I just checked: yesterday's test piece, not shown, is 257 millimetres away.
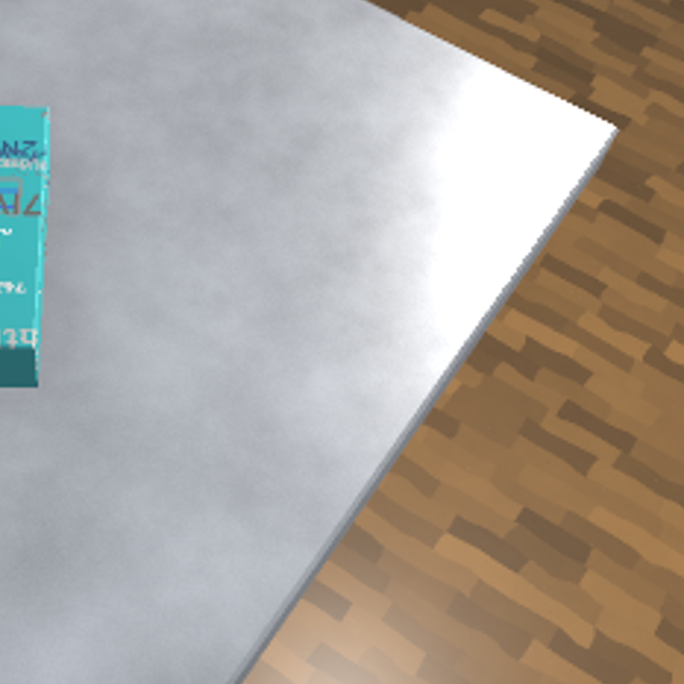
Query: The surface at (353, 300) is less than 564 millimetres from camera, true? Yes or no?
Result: yes
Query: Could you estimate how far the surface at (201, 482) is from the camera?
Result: Looks like 417 millimetres.
